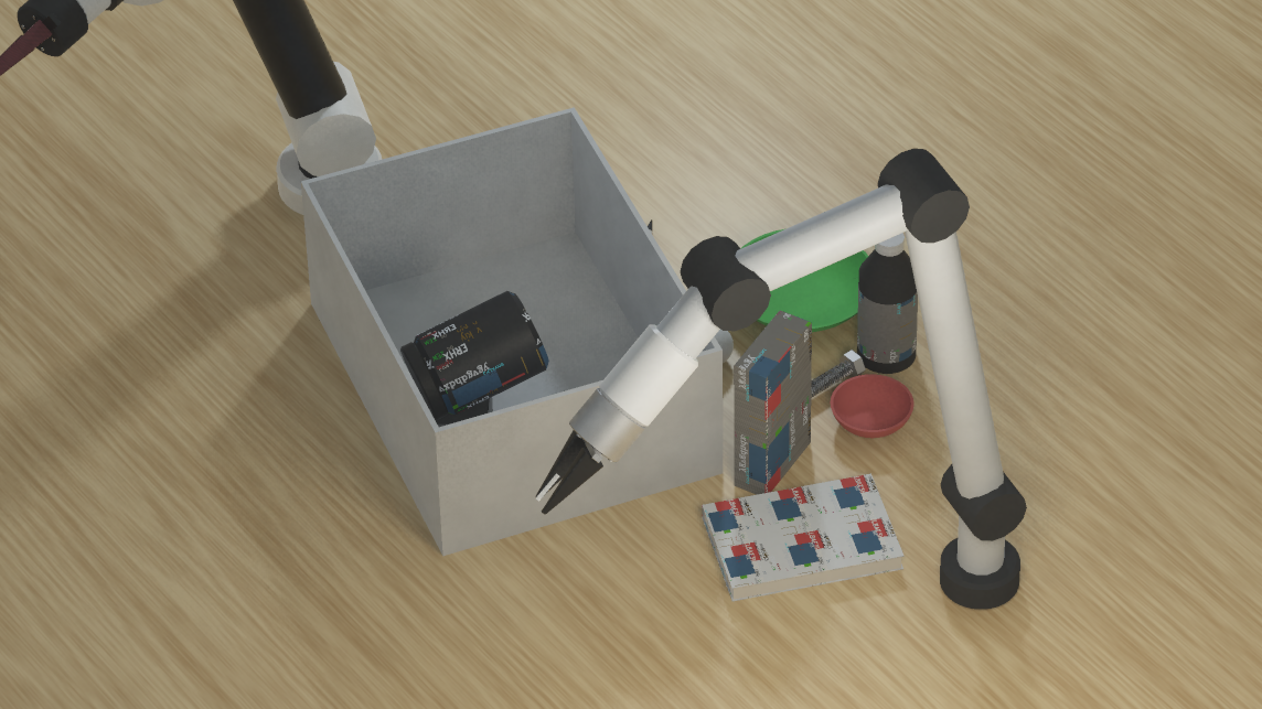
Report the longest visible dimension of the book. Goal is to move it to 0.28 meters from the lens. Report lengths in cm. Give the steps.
Distance from the camera ≈ 470.8 cm
Edges: (715, 553), (890, 520)
Size in the image = √((890 − 715)² + (553 − 520)²) = 178 px
Focal length ≈ 4780 px
True size = distance from the camera × size in the image / focal length = 470.8 × 178 / 4780 = 17.5 cm
